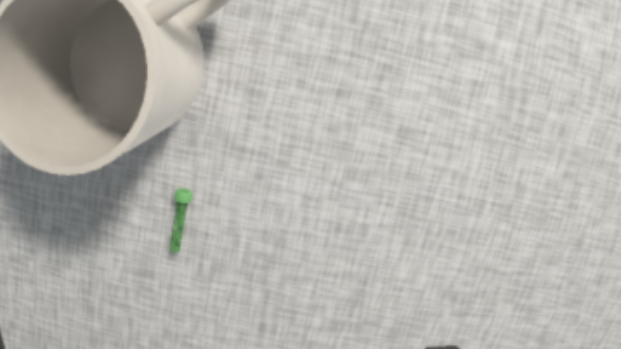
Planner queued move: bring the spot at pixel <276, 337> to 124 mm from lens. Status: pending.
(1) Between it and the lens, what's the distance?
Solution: It's roughly 285 mm from the lens.
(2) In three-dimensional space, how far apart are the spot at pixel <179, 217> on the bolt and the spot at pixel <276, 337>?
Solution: The distance is about 89 mm.
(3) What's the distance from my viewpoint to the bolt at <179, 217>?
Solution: Estimated at 260 mm.
